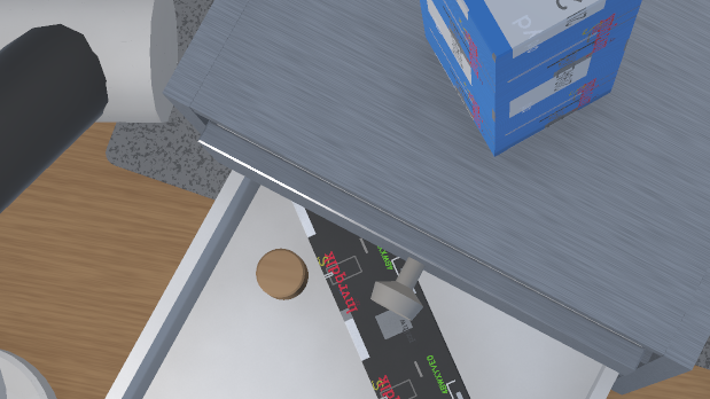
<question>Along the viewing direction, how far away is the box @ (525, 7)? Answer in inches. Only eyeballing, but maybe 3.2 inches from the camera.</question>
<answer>24.3 inches</answer>
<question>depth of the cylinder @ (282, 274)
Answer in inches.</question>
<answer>38 inches</answer>
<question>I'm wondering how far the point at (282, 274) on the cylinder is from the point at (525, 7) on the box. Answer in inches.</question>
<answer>15.3 inches</answer>
